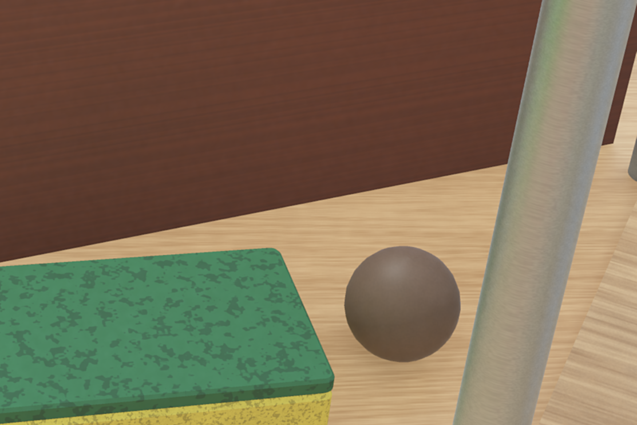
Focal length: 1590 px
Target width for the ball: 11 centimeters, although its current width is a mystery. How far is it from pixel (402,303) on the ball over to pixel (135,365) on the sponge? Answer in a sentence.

The segment joining pixel (402,303) on the ball and pixel (135,365) on the sponge has a length of 9.5 centimeters.

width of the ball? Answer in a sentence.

The width across the ball works out to 3.9 centimeters.

